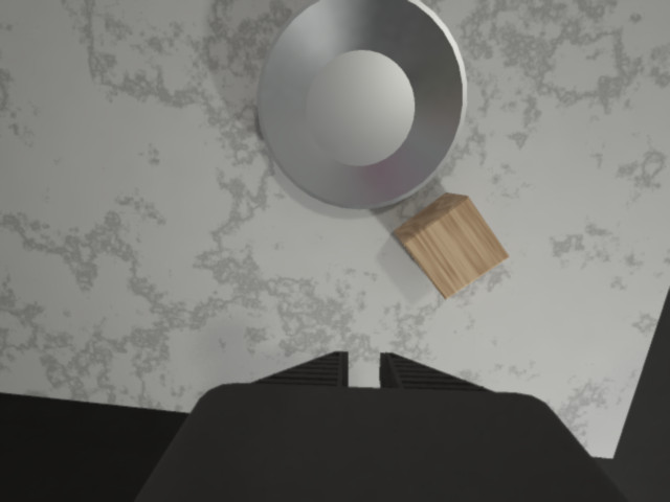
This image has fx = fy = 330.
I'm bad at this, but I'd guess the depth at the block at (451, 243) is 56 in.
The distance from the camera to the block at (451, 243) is 8.8 in.
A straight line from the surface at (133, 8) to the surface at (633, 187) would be 16.1 in long.
